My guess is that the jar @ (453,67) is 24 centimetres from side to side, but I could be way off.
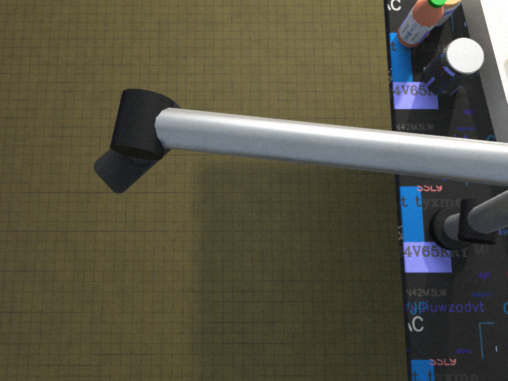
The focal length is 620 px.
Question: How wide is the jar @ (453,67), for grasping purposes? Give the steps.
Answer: Distance: about 109.0 cm
Opposite edges: (439, 53), (467, 80)
Size in the image = sqrt((467 - 439)^2 + (80 - 53)^2) = 39 px
Real size = distance * size in the image / focal length = 109.0 * 39 / 620 = 6.9 cm
